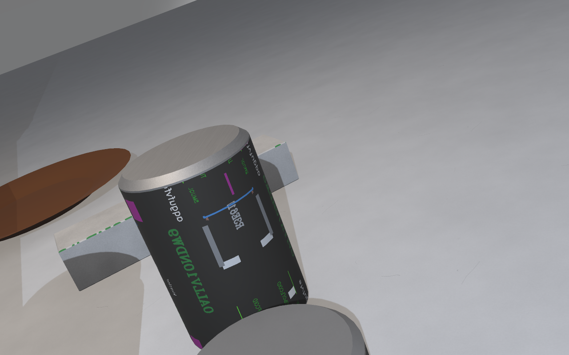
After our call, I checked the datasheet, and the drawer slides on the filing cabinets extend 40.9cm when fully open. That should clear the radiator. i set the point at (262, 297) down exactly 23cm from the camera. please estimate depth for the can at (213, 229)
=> 21.6cm
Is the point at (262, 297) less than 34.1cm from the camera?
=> yes
